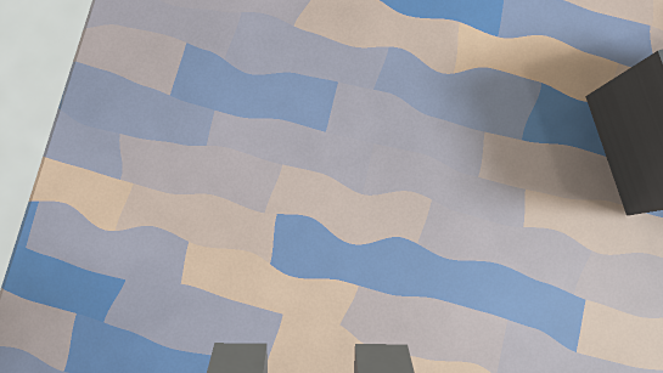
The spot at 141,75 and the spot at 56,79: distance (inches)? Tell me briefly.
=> They're about 42.2 inches apart.
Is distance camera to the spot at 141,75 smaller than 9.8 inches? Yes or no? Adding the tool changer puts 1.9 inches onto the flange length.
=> Yes
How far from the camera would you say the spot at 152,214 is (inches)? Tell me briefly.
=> It's roughly 7.3 inches from the lens.
